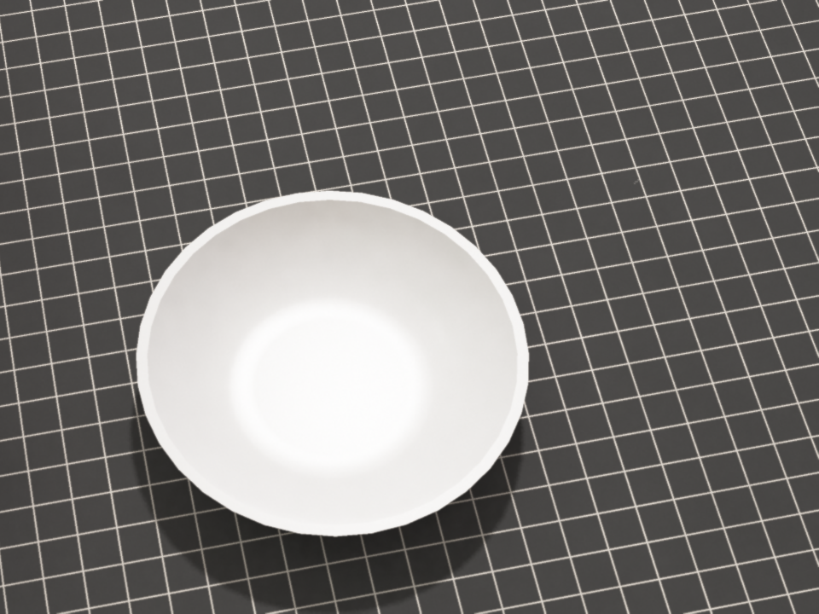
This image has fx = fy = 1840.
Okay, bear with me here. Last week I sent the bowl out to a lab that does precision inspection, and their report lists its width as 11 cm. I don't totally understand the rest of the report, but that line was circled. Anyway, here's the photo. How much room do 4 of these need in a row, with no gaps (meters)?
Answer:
That would be 0.44 m.
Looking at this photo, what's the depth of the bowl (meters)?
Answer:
The depth is 0.538 m.
